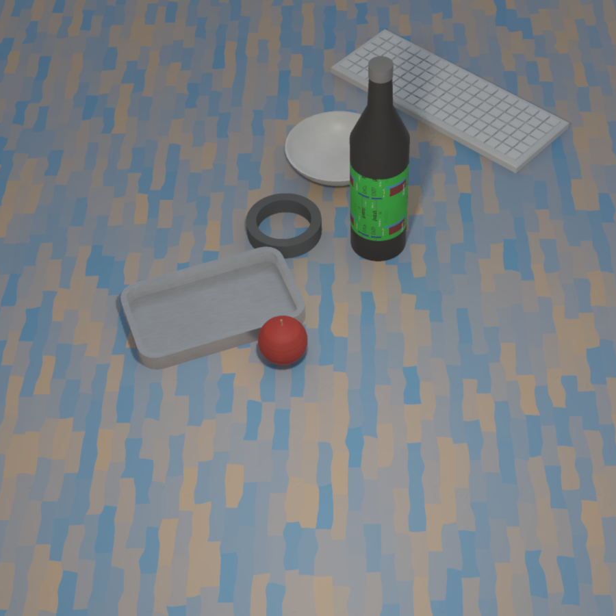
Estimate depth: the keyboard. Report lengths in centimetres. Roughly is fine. 181 centimeters
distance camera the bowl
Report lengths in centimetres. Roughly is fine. 177 centimeters
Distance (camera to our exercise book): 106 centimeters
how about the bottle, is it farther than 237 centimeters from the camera no
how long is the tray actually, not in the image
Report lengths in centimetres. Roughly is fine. 22 centimeters
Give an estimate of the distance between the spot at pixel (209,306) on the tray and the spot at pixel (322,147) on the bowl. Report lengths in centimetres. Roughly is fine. 34 centimeters
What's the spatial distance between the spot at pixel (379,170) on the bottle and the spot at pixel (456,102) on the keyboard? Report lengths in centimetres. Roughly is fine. 37 centimeters
